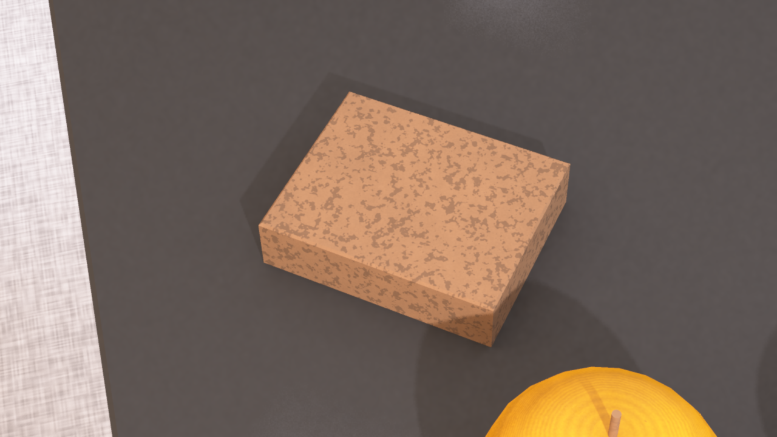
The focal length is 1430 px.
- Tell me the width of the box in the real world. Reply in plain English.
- Close to 87mm.
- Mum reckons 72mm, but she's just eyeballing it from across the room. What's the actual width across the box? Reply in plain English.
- Looks like 87mm.
